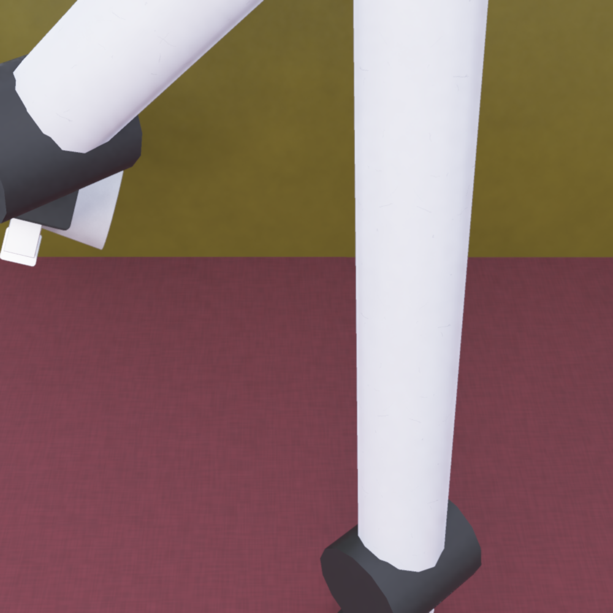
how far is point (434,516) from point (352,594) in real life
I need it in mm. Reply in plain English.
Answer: 79 millimetres
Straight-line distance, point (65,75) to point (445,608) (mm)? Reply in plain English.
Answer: My estimate is 466 millimetres.
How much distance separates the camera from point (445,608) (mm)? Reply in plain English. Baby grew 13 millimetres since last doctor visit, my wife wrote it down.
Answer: Depth: 675 millimetres.
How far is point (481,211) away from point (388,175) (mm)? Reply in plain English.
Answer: About 573 millimetres apart.
